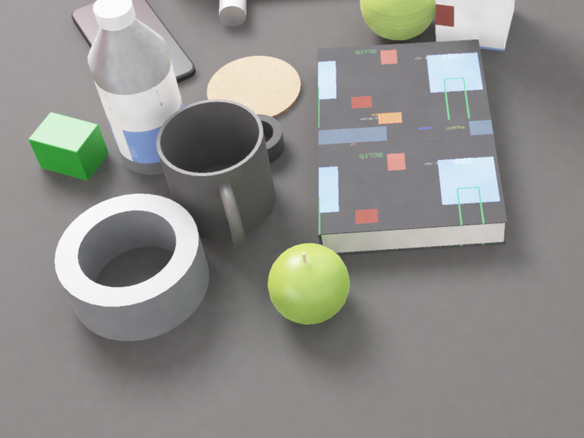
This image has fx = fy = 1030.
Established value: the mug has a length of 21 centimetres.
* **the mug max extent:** 21 centimetres.
